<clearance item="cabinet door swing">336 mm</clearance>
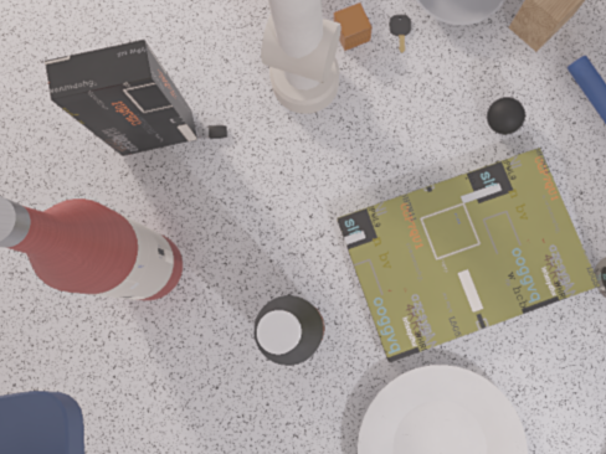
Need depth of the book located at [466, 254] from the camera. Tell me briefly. Approximately 617 mm.
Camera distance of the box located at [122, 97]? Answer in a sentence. The depth is 526 mm.
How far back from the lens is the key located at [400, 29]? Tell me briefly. Close to 678 mm.
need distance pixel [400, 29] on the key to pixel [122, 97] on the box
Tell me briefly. Approximately 340 mm.
